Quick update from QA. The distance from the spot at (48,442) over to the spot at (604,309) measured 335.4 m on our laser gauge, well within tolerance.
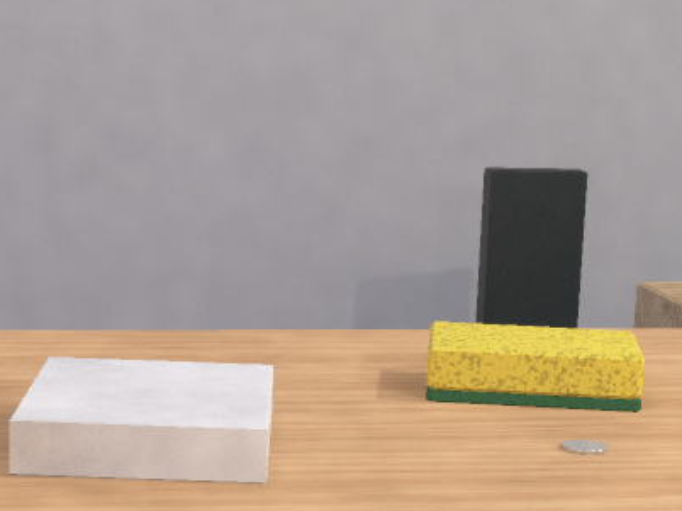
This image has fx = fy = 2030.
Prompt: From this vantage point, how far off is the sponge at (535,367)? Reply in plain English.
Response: Approximately 99.8 cm.

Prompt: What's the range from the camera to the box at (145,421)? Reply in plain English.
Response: Maybe 83.7 cm.

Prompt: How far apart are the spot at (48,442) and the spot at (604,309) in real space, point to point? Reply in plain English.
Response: It looks closer to 335.4 cm, so I'd double-check that 335.4 m.

